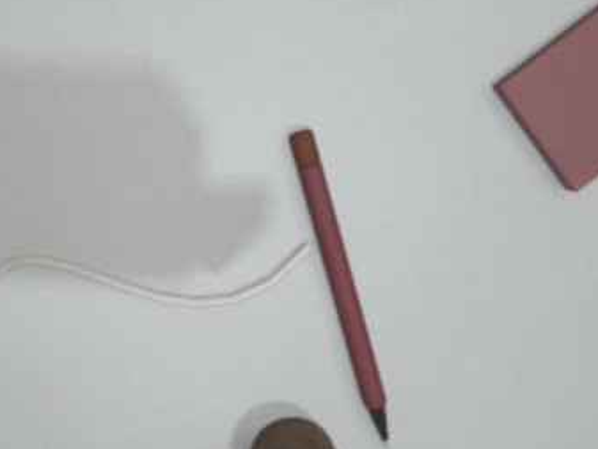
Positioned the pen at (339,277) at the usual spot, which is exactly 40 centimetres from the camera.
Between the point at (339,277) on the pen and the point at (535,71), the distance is 14 centimetres.
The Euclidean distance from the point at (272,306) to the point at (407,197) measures 9 centimetres.
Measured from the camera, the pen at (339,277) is 40 centimetres away.
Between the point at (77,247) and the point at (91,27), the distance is 11 centimetres.
